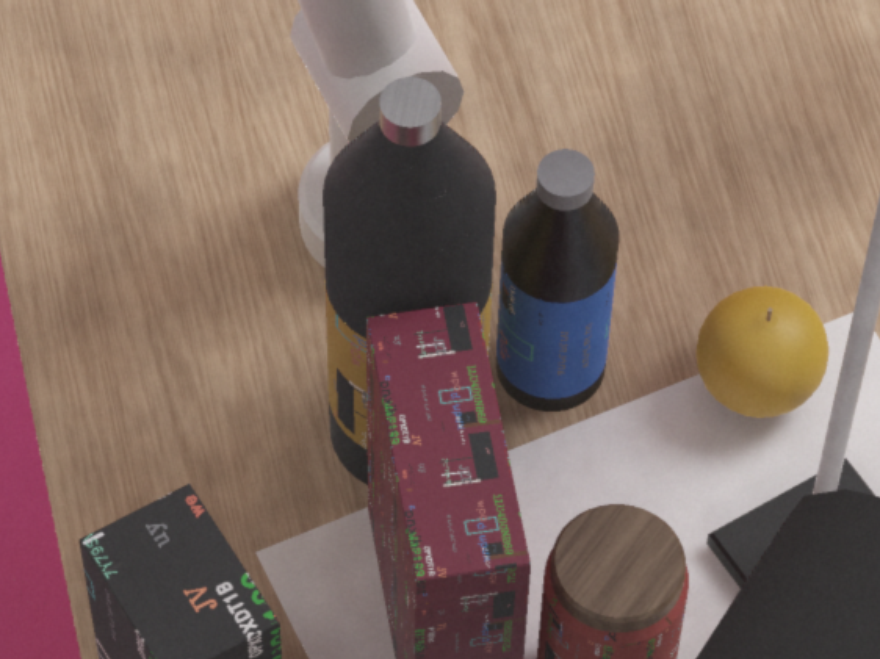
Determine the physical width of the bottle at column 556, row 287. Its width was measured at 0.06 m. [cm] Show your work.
True span: about 6.0 cm (your figure)
So the width is 6.0 cm.
